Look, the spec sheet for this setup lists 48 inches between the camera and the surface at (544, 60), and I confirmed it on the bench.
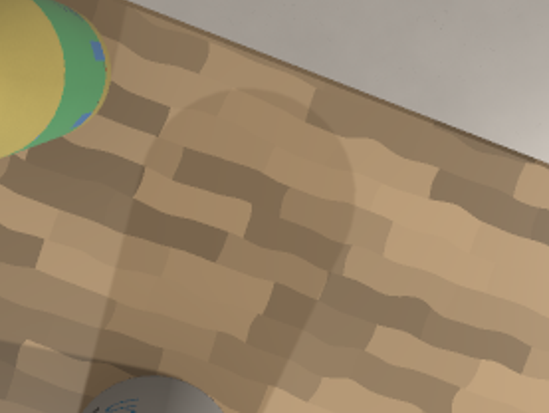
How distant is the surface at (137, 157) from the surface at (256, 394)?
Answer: approx. 5 inches
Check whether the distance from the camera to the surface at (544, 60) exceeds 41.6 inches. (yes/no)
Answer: yes
